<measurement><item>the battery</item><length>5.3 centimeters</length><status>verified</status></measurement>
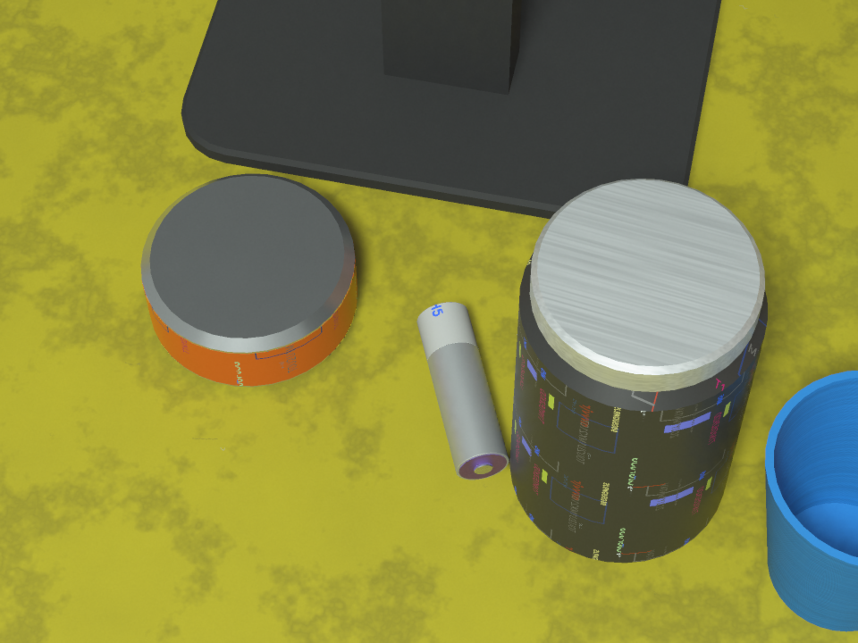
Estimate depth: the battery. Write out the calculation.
Actual span = 5.3 cm, as given
Edges: (440, 304), (485, 477)
Apparent span = sqrt((485 - 440)^2 + (477 - 304)^2) = 179 px
Focal length: about 2030 px
Distance = focal length * actual span / apparent span = 2030 * 5.3 / 179 = 60.1 cm
